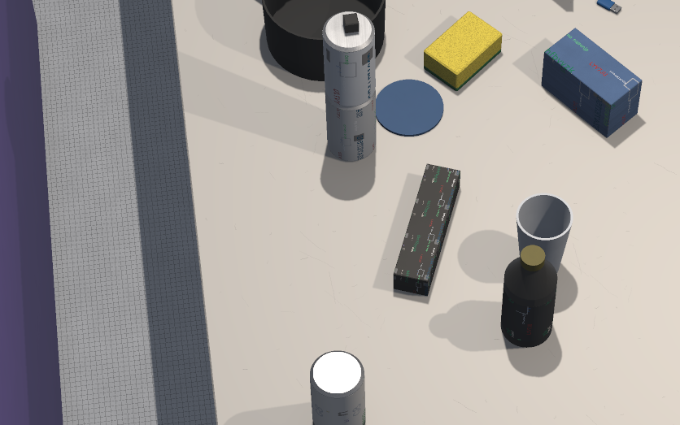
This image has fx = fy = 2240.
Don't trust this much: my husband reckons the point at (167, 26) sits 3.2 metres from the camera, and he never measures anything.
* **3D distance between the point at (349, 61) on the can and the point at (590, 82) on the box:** 0.36 metres.
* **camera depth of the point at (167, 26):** 4.11 metres.
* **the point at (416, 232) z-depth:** 2.9 metres.
